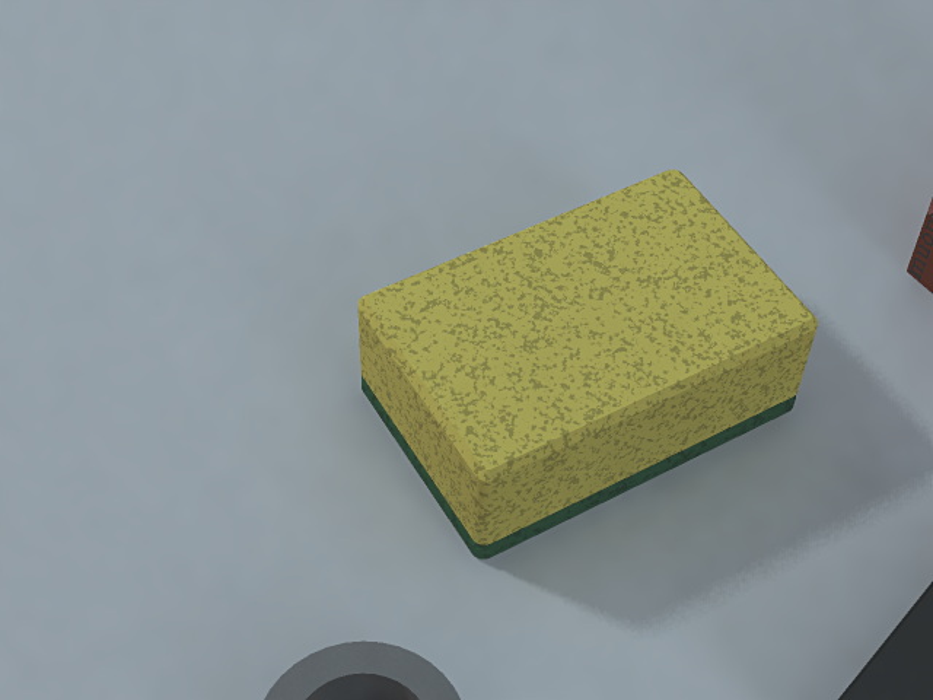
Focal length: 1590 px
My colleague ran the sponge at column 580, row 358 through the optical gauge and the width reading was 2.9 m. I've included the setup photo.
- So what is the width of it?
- That 2.9 m doesn't fit this picture. I'd estimate 2.9 in.
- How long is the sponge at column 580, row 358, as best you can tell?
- 4.3 in
